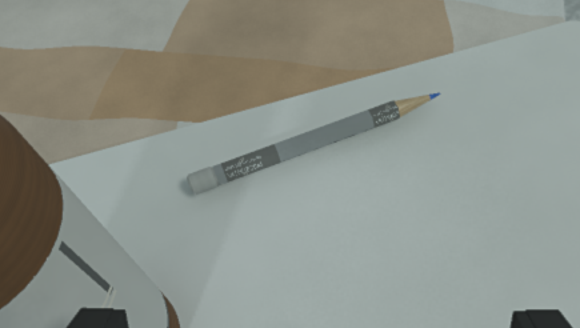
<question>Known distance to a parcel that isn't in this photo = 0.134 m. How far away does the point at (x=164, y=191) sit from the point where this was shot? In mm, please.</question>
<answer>248 mm.</answer>
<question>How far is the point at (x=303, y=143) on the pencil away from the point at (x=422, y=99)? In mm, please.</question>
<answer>59 mm.</answer>
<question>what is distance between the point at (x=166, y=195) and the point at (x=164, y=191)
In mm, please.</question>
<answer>2 mm.</answer>
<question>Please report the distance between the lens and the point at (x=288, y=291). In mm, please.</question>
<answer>214 mm.</answer>
